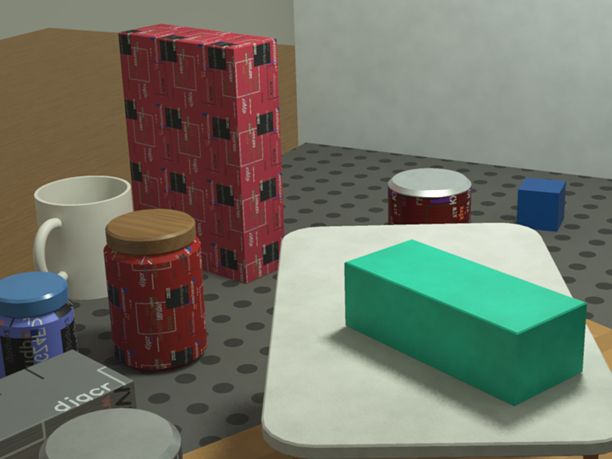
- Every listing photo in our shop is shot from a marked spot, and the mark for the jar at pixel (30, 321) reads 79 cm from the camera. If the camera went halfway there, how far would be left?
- It works out to 39.5 cm.
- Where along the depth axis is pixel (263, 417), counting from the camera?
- Along the camera's viewing axis, pixel (263, 417) is 53.6 cm out.
